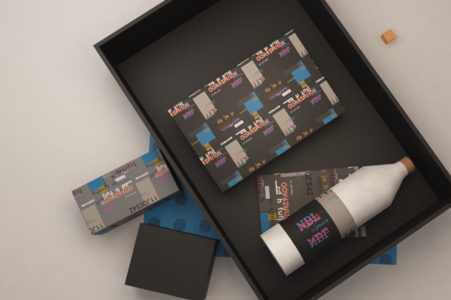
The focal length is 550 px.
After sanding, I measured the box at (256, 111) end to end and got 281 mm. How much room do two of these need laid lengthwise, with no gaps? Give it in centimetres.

56.2 cm

